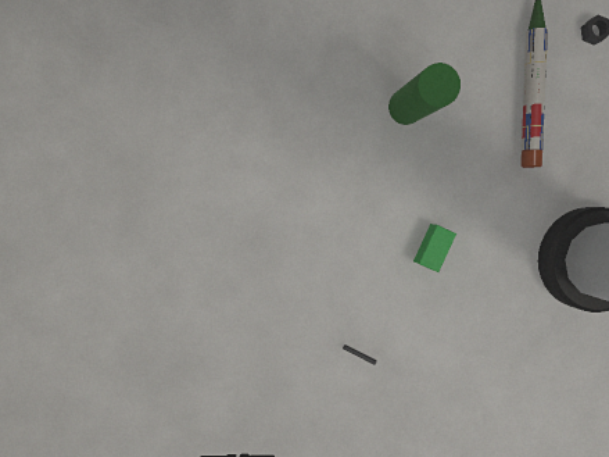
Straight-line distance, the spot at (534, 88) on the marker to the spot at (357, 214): 7 inches.
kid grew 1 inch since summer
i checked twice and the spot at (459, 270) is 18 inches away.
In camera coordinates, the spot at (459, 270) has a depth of 18 inches.
